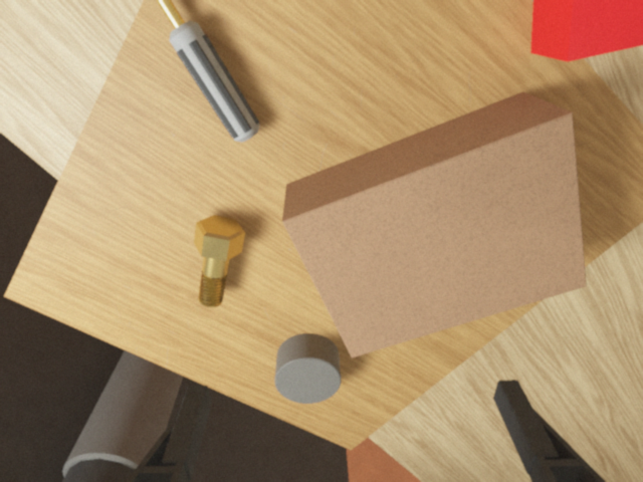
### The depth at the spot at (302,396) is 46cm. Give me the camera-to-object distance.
46cm.

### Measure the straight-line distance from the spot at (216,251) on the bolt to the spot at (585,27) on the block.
About 31.8cm.

